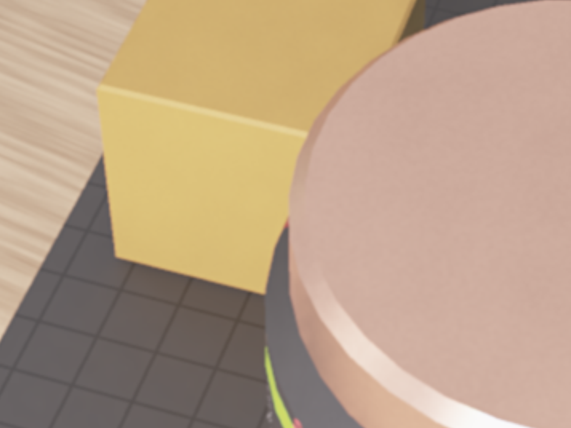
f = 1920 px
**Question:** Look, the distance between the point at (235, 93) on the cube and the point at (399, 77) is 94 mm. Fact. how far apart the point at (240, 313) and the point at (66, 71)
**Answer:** I get 91 mm.

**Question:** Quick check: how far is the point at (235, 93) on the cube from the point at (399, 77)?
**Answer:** It comes to 94 mm.

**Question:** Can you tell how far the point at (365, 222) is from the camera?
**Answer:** That's 287 mm.

